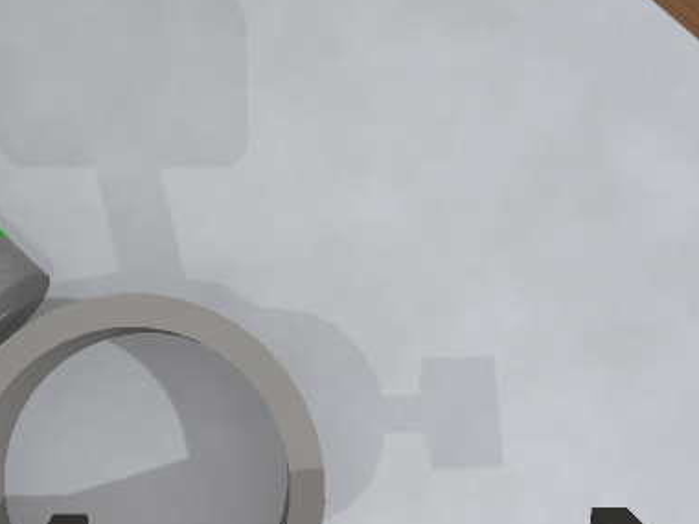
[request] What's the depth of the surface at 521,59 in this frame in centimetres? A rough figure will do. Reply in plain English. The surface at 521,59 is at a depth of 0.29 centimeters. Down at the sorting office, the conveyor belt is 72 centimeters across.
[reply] It looks closer to 22 centimeters, so I'd double-check that 0.29 centimeters.
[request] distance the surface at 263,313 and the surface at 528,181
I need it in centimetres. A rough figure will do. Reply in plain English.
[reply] I'd say 8 centimeters.
